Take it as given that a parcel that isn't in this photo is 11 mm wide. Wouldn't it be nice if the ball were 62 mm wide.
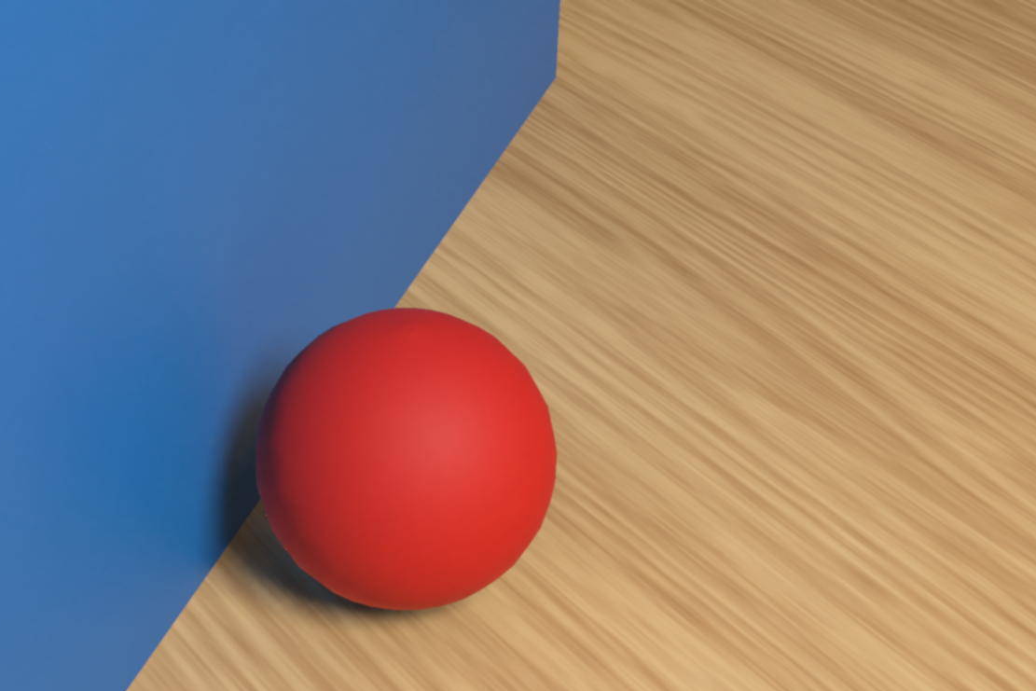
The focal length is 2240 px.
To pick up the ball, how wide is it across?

48 mm

